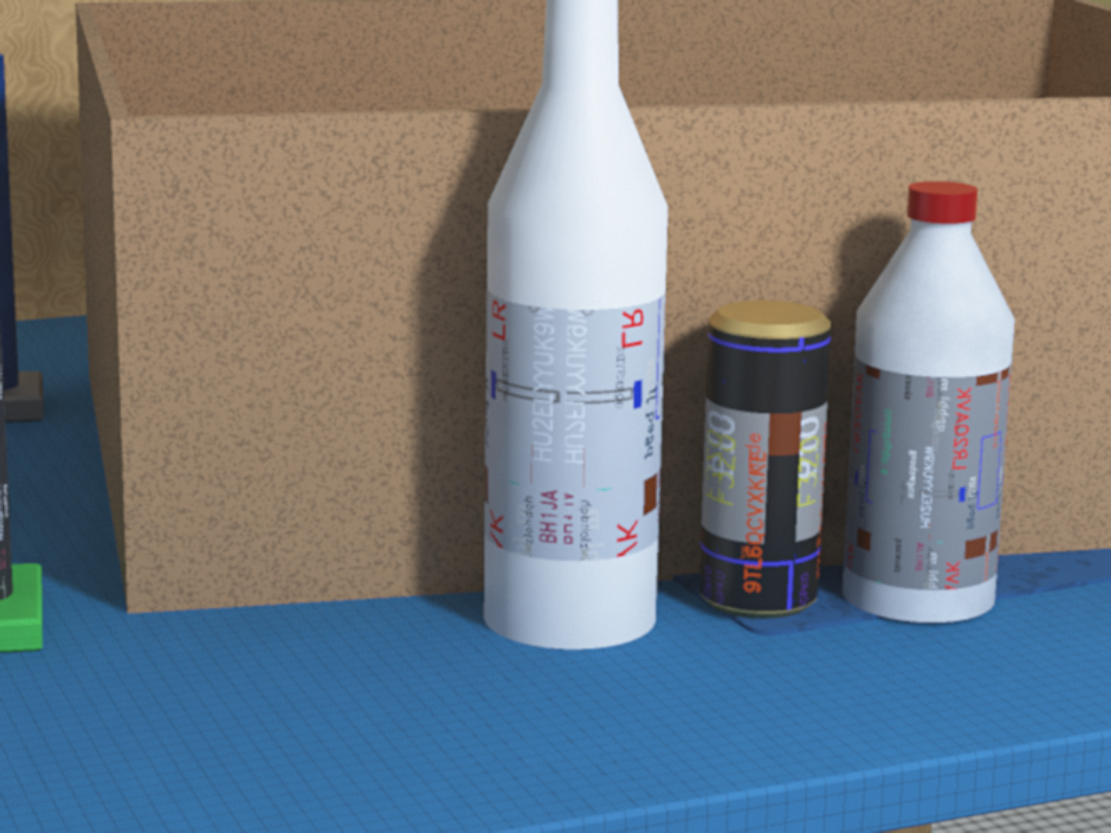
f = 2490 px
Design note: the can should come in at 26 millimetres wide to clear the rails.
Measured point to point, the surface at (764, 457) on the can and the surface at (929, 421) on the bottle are 73 millimetres apart.
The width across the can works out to 51 millimetres.
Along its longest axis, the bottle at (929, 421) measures 193 millimetres.
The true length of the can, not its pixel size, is 140 millimetres.
